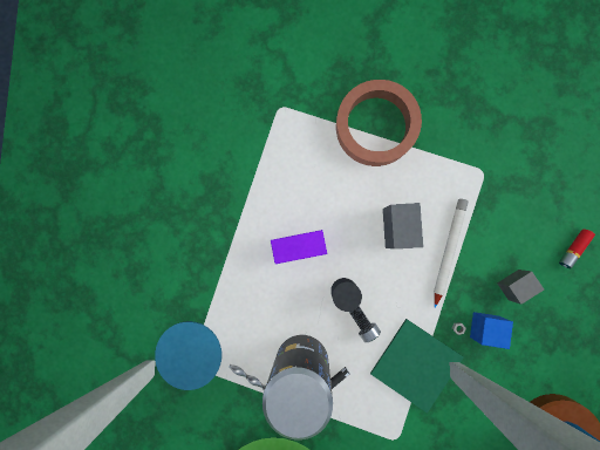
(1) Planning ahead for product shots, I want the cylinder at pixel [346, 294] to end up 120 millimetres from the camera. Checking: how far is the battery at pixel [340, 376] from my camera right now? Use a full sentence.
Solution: Measured from the camera, the battery at pixel [340, 376] is 430 millimetres away.
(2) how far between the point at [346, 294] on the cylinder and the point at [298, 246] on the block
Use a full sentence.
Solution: From the point at [346, 294] on the cylinder to the point at [298, 246] on the block it is 78 millimetres.
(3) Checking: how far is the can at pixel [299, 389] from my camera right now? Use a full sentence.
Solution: The z-distance from the camera to the can at pixel [299, 389] is 322 millimetres.
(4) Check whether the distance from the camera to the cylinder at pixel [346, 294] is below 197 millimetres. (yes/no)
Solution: No
